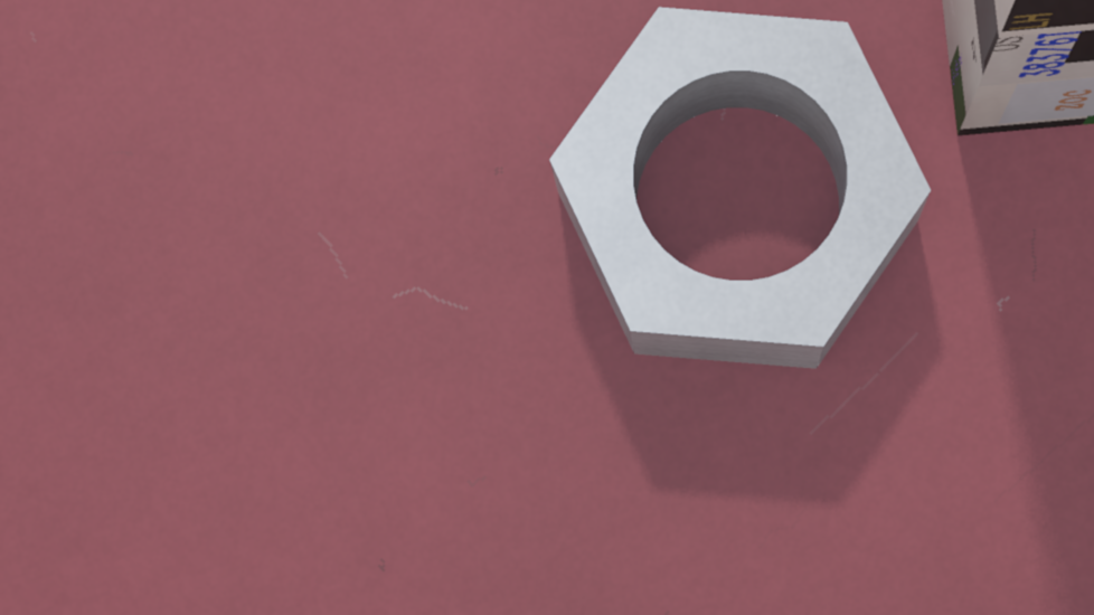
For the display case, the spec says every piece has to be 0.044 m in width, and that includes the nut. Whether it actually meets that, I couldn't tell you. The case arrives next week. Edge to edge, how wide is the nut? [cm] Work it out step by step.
Distance from the camera ≈ 34.2 cm
Edge pixels: (553, 172), (924, 203)
Size in pixels = √((924 - 553)² + (203 - 172)²) = 372 px
Focal length ≈ 2950 px
Real size = distance from the camera × size in pixels / focal length = 34.2 × 372 / 2950 = 4.3 cm
